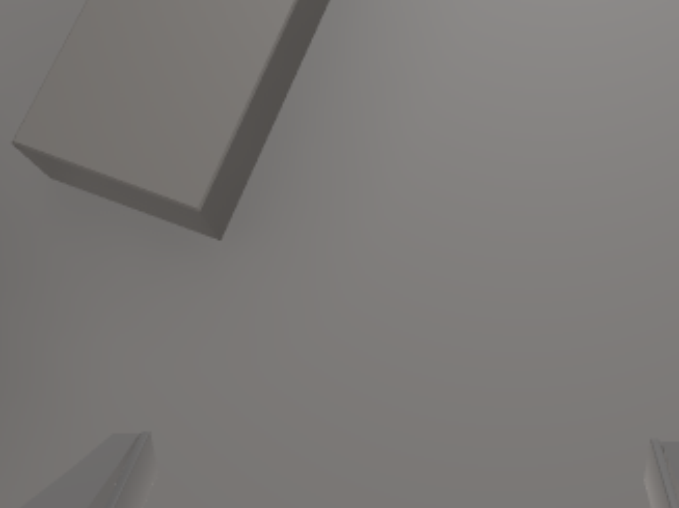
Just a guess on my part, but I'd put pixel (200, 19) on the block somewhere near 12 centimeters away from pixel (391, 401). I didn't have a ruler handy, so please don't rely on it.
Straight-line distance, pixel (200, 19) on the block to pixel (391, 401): 11.2 centimeters.
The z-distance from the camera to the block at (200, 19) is 24.1 centimeters.
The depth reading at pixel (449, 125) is 25.5 centimeters.
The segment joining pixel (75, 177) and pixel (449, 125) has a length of 10.2 centimeters.
